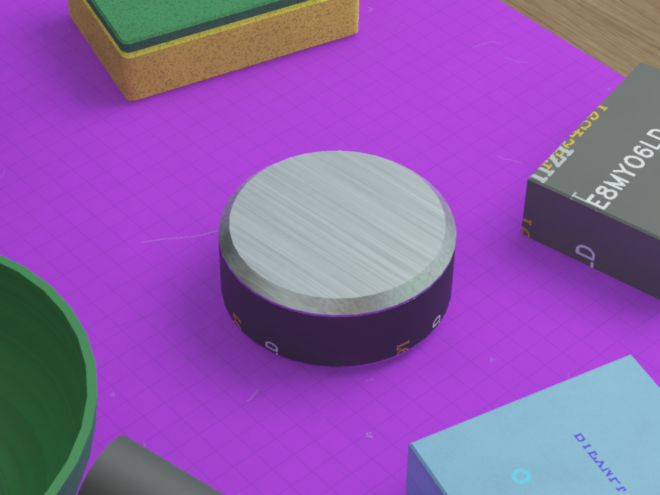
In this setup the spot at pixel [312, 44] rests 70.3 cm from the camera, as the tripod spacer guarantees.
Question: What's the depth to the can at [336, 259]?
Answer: 56.1 cm.

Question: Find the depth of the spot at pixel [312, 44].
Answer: 70.3 cm.

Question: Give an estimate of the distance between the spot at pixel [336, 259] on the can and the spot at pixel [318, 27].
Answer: 16.9 cm.

